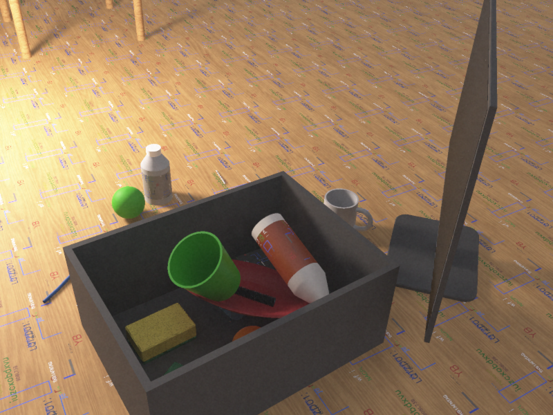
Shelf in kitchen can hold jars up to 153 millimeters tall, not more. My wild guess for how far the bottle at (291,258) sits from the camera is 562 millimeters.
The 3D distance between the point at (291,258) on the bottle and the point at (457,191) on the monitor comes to 267 millimeters.
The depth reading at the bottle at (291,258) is 884 millimeters.
